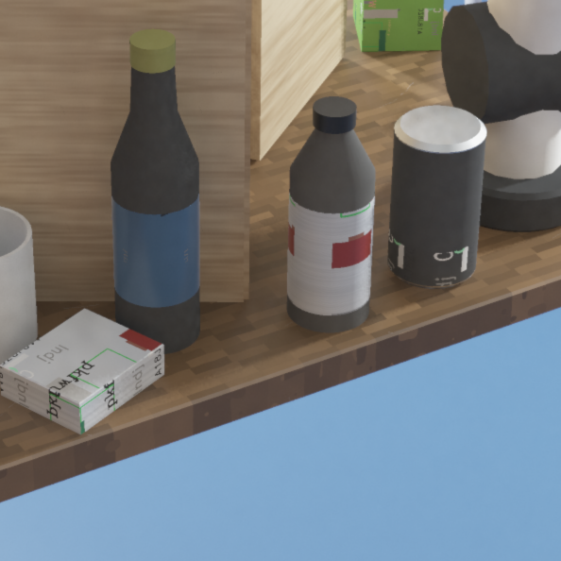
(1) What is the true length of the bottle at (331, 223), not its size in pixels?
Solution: 17 cm.
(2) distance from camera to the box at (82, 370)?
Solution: Depth: 141 cm.
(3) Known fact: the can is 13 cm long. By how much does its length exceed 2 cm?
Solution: Going by the figure you gave, it's 11 cm.
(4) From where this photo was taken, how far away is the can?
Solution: The camera is 146 cm from the can.
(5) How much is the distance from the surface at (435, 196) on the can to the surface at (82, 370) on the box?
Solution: I get 28 cm.
